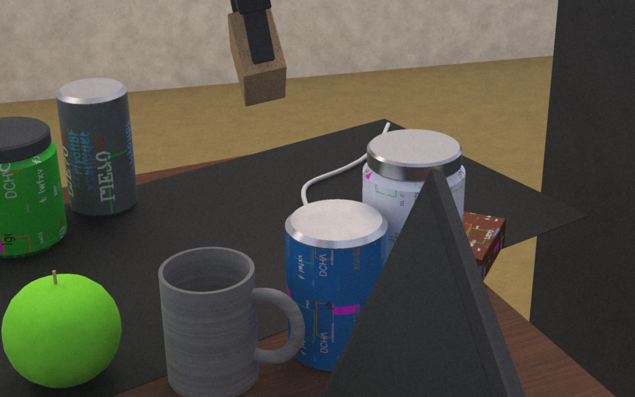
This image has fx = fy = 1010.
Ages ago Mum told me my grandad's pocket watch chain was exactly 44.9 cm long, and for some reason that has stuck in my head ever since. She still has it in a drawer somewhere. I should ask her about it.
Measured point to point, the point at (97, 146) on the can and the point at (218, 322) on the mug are 31.9 cm apart.
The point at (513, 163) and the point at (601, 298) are 187.9 cm apart.
